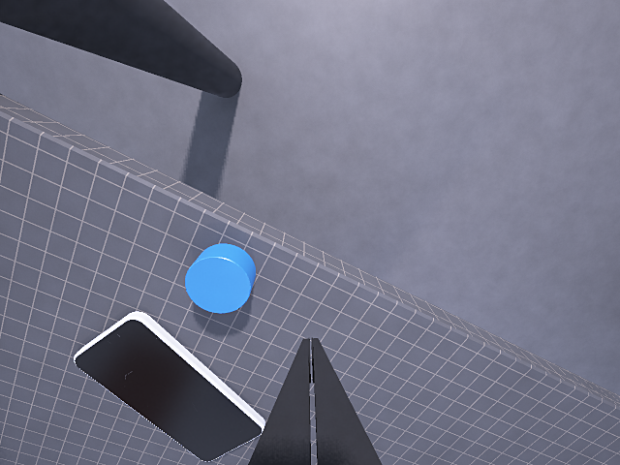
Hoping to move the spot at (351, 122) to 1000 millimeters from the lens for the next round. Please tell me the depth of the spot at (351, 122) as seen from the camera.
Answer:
approximately 766 millimeters
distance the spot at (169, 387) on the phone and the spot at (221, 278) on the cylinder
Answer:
approximately 117 millimeters
